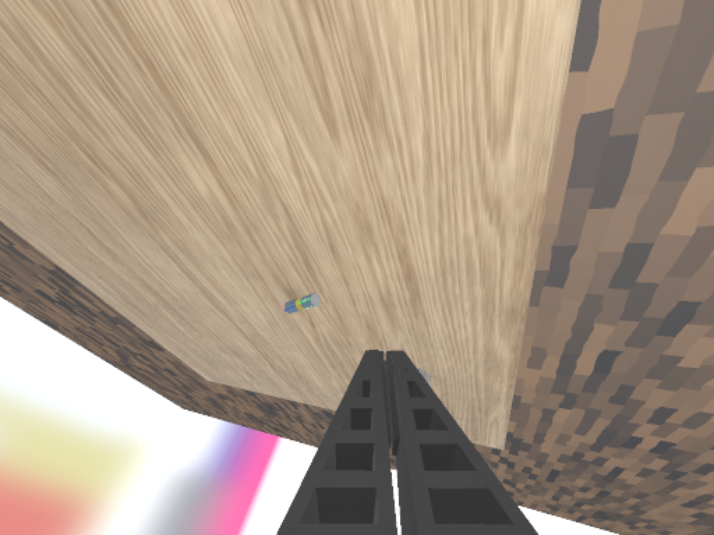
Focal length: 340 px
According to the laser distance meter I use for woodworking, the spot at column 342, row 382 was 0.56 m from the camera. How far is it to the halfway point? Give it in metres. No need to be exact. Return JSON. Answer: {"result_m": 0.28}
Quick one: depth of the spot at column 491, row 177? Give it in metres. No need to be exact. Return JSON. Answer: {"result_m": 0.21}
